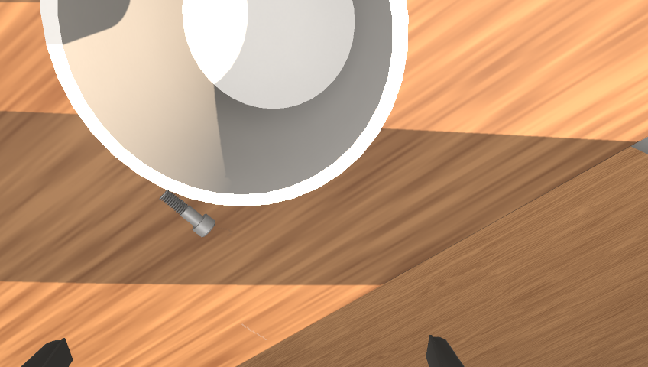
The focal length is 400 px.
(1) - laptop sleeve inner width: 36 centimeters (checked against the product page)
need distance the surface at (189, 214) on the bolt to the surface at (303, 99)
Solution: About 7 centimeters.
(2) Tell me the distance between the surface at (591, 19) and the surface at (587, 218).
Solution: About 109.7 centimeters.
